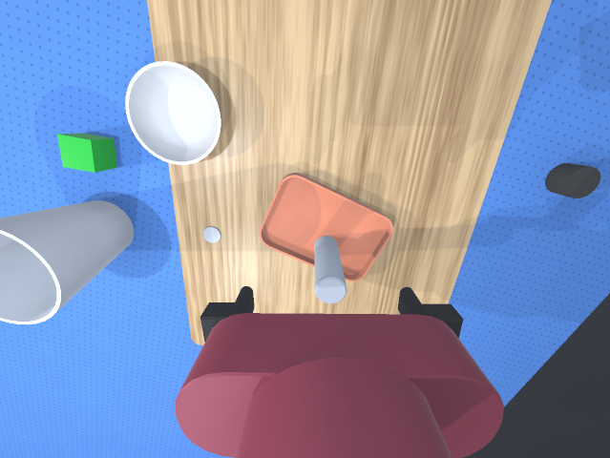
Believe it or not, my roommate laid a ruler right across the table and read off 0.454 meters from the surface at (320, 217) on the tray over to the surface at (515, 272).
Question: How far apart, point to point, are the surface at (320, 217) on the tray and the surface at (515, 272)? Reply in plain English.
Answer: 0.454 meters

